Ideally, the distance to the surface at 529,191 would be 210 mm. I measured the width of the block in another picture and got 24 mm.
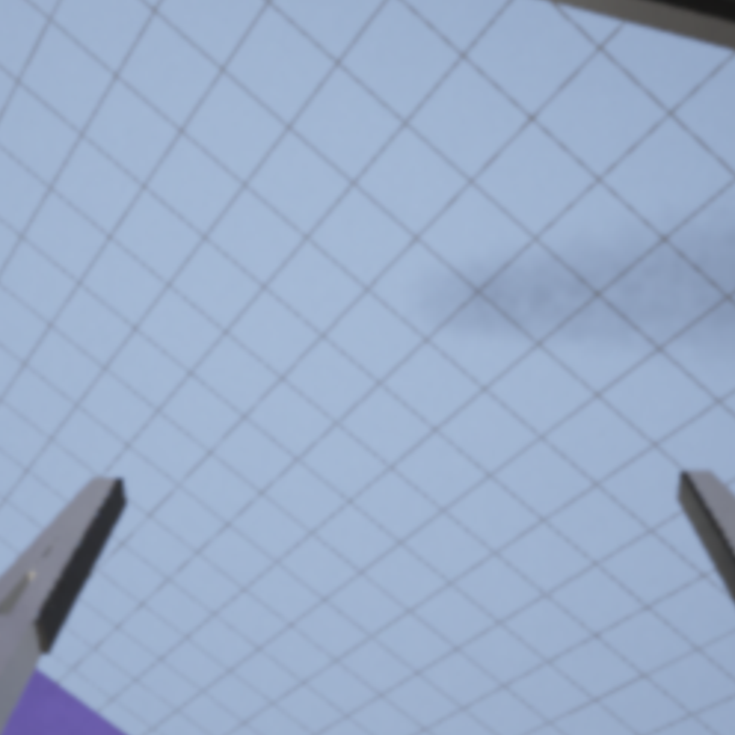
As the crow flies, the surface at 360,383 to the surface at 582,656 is 107 mm.
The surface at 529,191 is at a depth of 167 mm.
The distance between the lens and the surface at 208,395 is 225 mm.
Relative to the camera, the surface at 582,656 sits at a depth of 240 mm.
